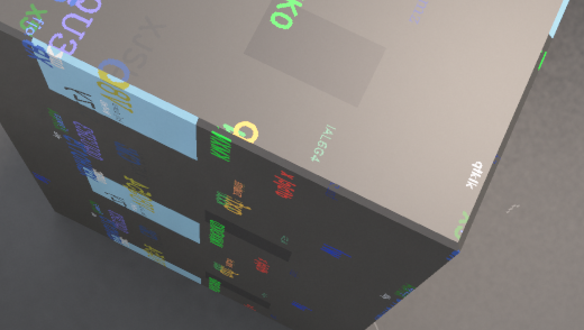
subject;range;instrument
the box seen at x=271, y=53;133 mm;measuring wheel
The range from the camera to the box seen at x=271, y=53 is 133 mm.
